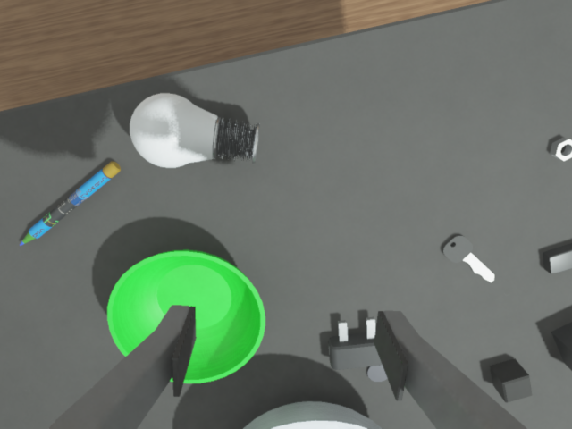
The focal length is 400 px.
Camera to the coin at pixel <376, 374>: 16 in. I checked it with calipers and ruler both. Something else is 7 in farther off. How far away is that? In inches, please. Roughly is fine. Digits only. 23
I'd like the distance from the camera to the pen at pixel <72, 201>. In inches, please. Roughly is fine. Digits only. 13
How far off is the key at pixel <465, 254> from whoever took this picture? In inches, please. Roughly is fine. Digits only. 14
